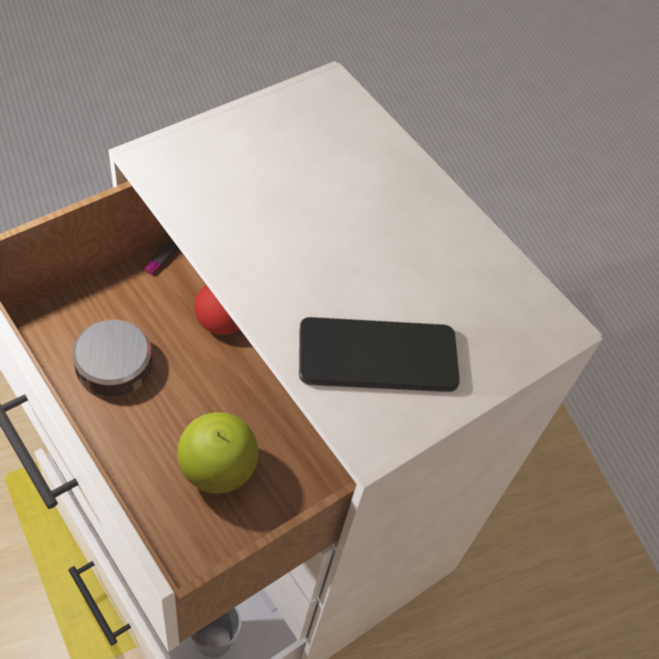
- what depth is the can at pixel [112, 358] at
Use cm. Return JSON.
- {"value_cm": 102.1}
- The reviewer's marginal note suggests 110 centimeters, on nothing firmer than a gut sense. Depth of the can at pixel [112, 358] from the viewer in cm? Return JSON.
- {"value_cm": 102.1}
